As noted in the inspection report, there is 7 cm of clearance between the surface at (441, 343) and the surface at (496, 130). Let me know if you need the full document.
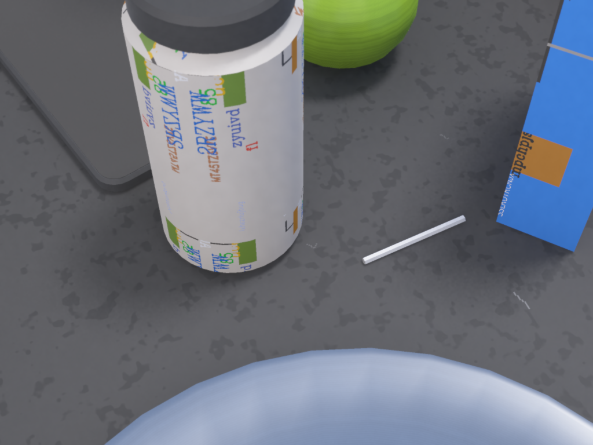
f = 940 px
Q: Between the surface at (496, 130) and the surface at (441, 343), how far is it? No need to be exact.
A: 7 cm.
